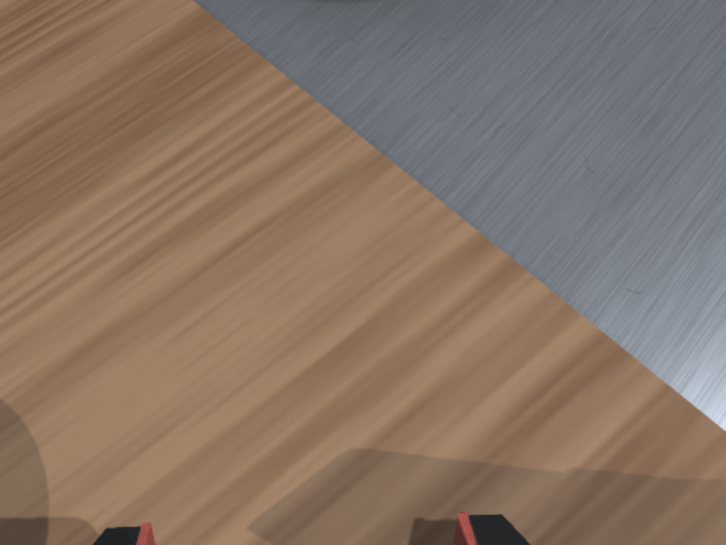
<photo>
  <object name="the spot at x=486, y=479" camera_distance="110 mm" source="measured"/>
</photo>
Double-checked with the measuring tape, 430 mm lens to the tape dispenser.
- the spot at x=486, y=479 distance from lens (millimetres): 110
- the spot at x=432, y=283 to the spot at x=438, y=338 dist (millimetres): 13
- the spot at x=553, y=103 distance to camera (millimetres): 157
